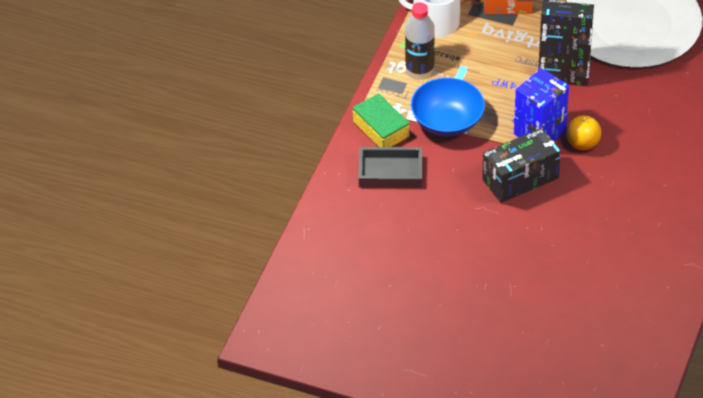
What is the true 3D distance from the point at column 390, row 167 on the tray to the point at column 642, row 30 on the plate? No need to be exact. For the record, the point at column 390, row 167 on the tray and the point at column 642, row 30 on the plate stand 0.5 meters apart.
0.5 meters
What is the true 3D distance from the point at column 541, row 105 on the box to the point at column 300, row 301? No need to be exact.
~0.5 meters
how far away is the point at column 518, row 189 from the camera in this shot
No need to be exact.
~3.8 meters
